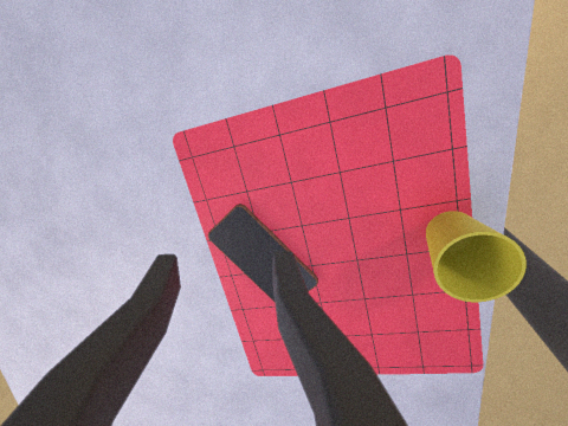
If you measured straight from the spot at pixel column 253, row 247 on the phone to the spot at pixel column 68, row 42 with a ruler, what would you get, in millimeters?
Just about 345 mm.
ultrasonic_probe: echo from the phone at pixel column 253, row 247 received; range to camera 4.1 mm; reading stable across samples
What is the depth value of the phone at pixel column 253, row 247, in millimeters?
Roughly 423 mm. The 4.1 mm figure must have the wrong number or unit.
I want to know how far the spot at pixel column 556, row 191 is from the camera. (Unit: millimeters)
It's 1148 mm away.
